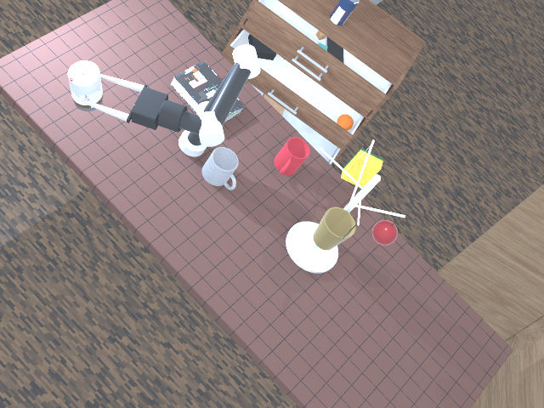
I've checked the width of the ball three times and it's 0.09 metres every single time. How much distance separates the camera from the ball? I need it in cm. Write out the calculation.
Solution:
Real size = 9.0 cm (your figure)
Opposite edges: (376, 223), (393, 241)
Size in the image = sqrt((393 - 376)**2 + (241 - 223)**2) = 25 px
Focal length ~ 960 px
Distance from the camera = focal length * real size / size in the image = 960 * 9.0 / 25 = 345.6 cm
